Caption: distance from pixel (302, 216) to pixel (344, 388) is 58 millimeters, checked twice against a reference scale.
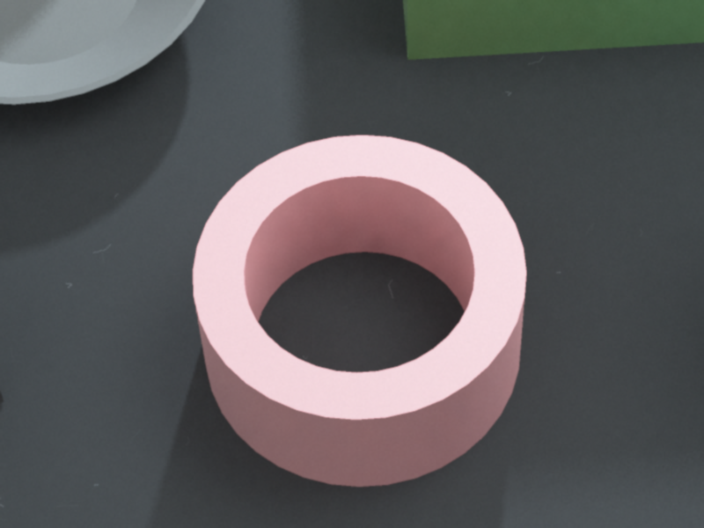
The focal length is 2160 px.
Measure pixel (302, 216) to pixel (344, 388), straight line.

58 millimeters

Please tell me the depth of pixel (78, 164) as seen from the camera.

583 millimeters

